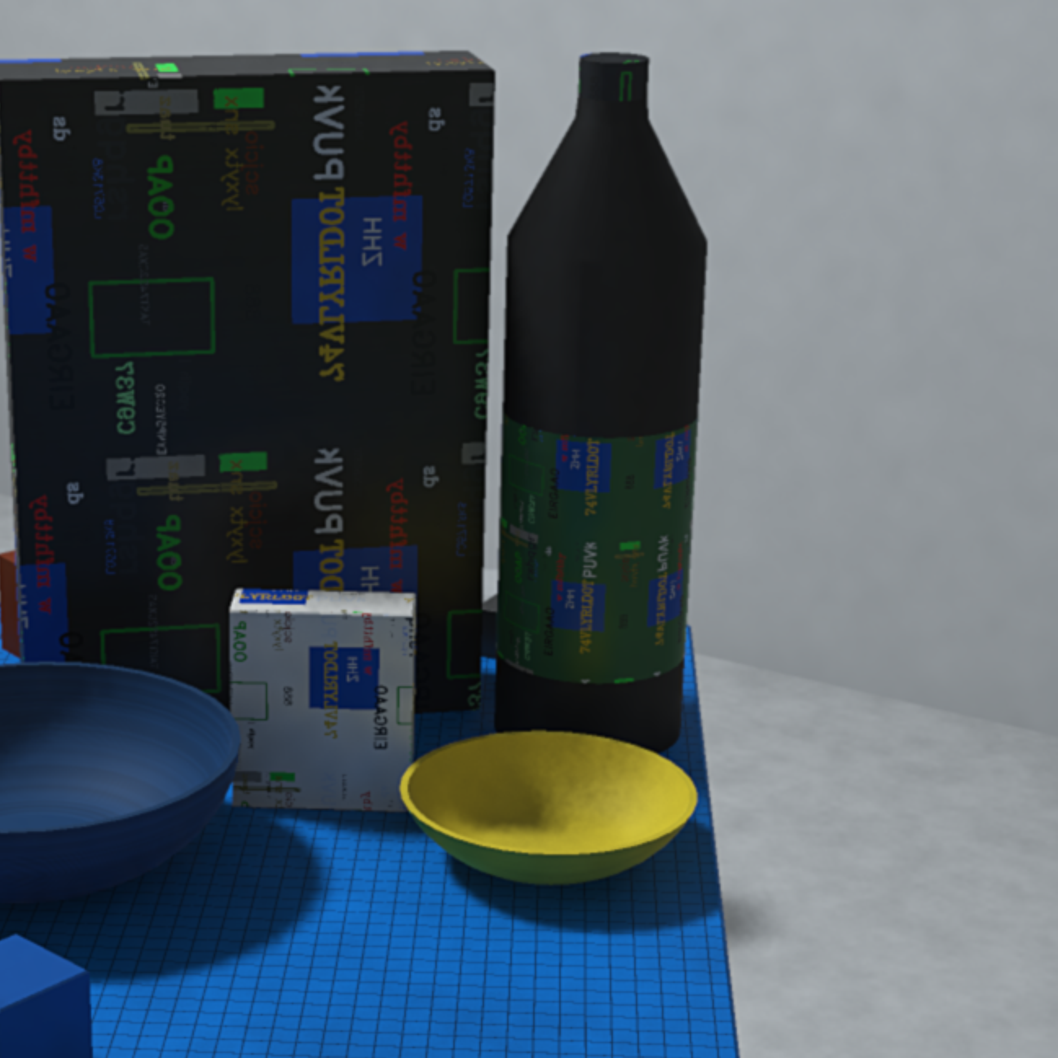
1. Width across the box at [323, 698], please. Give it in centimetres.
7.8 cm
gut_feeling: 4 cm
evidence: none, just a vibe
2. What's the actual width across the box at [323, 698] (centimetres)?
7.8 cm
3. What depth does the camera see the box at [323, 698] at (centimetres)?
112.2 cm
